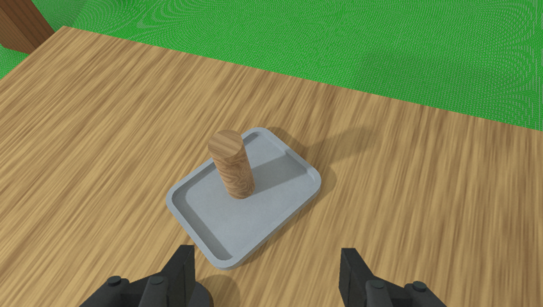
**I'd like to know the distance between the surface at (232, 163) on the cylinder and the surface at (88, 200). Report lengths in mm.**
212

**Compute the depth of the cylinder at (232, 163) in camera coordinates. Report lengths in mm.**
318

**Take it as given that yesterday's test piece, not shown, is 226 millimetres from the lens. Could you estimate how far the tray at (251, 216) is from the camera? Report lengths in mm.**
368

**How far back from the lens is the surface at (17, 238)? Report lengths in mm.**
384

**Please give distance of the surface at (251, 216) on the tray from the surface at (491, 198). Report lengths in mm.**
262

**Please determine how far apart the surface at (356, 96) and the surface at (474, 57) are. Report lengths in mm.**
1419

